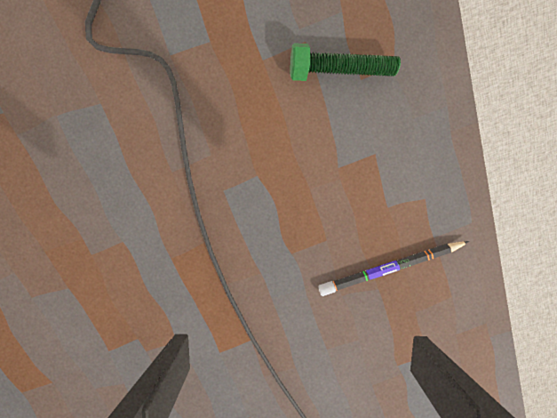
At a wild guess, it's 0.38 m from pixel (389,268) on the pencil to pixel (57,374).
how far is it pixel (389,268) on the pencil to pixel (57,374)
0.29 m.
